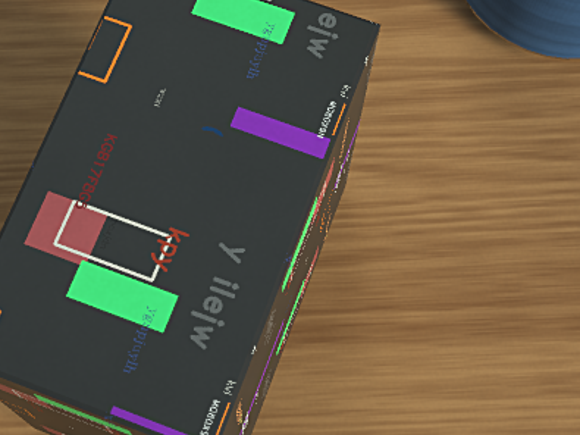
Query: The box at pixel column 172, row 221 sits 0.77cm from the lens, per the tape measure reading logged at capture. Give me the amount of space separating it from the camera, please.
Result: 0.77cm can't be right. It looks like about 17.9cm.
